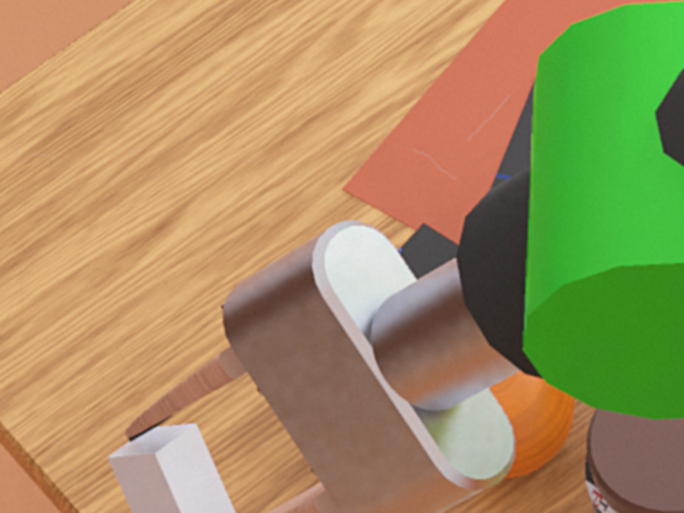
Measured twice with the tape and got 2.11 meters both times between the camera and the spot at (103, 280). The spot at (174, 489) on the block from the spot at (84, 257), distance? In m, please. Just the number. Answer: 0.4
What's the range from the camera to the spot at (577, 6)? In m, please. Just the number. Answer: 2.14
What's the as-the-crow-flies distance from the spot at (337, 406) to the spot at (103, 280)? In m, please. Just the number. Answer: 0.48
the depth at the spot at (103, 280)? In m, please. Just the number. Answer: 2.11
